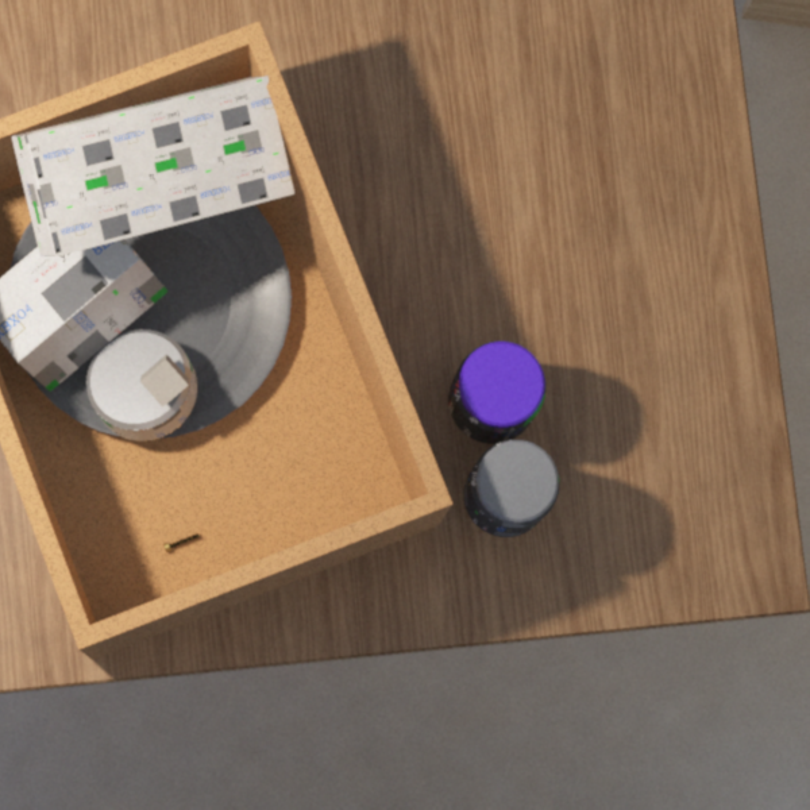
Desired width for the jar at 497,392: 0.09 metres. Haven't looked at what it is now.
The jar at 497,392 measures 0.07 metres across.
